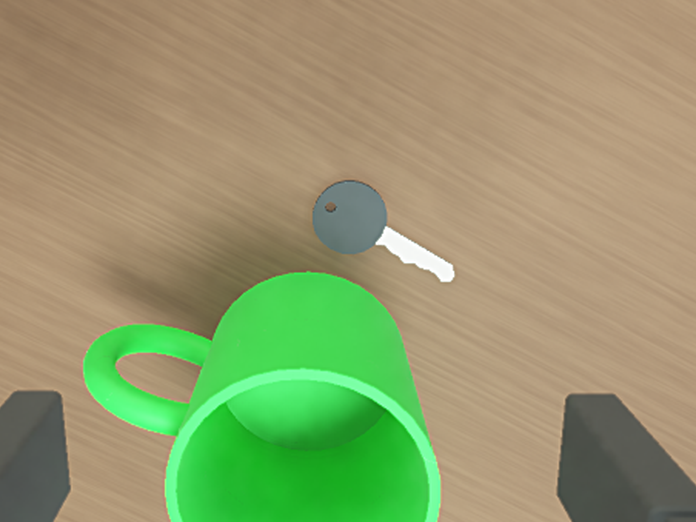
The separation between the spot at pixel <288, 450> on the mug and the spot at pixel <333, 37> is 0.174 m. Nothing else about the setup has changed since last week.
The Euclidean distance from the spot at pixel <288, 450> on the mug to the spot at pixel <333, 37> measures 0.174 m.
